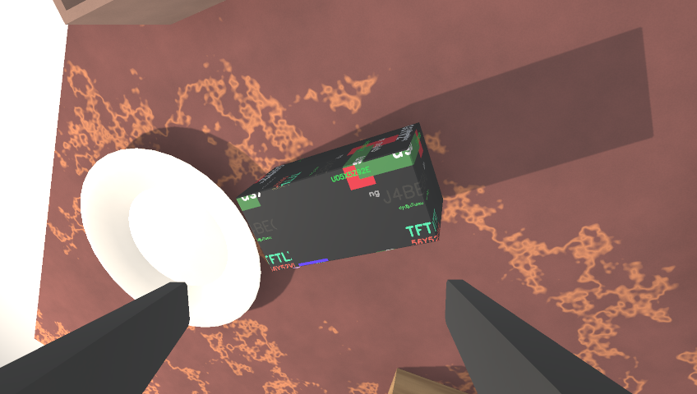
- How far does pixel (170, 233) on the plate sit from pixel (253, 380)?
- 21.1 centimetres
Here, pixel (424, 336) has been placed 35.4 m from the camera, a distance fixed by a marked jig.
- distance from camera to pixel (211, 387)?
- 48.4 centimetres
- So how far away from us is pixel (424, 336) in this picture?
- It looks closer to 35.4 centimetres, so I'd double-check that 35.4 m.
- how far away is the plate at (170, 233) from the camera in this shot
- 38.2 centimetres
